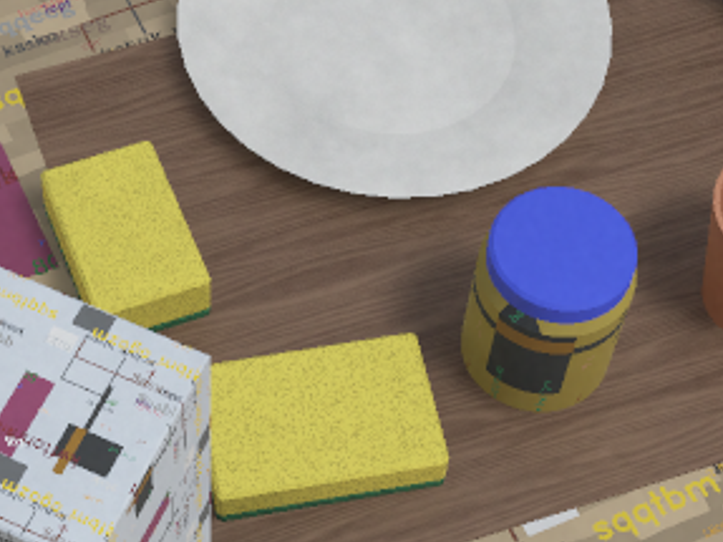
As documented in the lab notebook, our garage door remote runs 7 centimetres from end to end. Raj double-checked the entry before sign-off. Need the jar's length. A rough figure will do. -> Approximately 11 centimetres
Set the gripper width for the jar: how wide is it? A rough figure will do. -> Approximately 7 centimetres
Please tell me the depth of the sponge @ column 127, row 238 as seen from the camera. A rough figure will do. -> Approximately 99 centimetres
